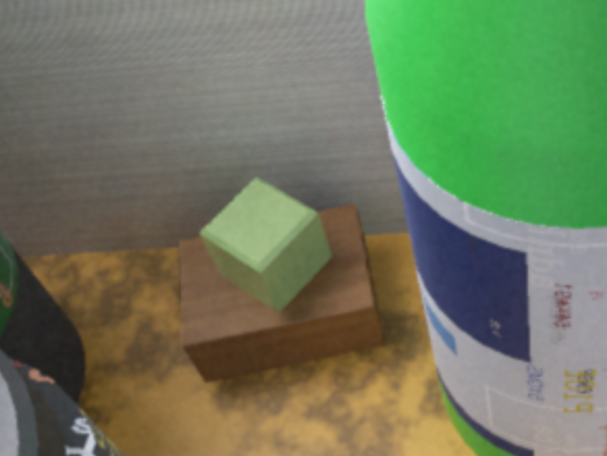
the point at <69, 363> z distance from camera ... 251 millimeters
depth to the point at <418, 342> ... 244 millimeters
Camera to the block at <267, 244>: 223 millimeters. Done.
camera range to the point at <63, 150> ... 249 millimeters
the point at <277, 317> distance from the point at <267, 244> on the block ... 21 millimeters
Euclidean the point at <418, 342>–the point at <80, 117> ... 99 millimeters
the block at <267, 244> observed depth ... 223 millimeters
